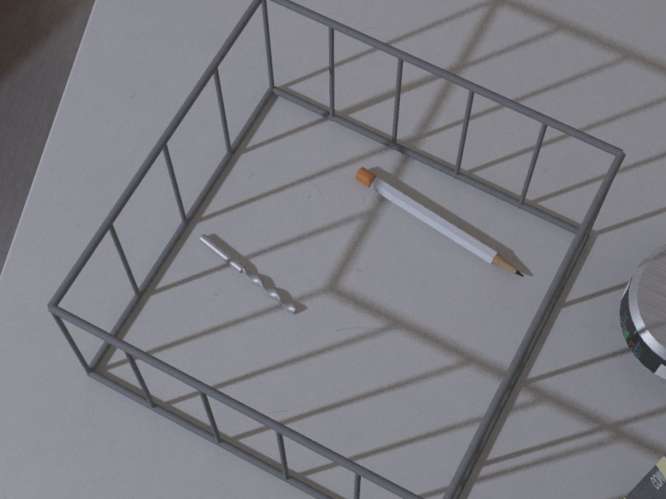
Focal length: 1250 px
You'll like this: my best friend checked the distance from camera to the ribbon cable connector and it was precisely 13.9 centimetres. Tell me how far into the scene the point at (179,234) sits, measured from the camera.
The point at (179,234) sits about 78.5 centimetres away.
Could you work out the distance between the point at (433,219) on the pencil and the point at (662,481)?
I get 23.1 centimetres.
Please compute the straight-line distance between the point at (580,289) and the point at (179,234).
About 25.4 centimetres, straight-line.
